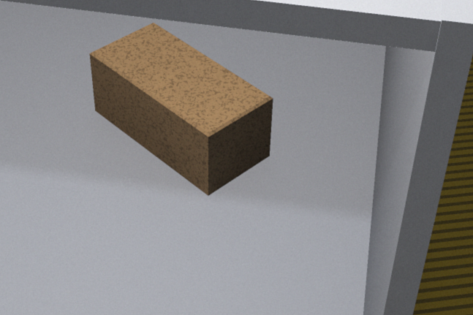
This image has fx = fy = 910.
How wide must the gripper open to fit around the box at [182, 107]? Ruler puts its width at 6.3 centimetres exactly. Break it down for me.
True span = 6.3 cm (from the question)
So the width is 6.3 cm.
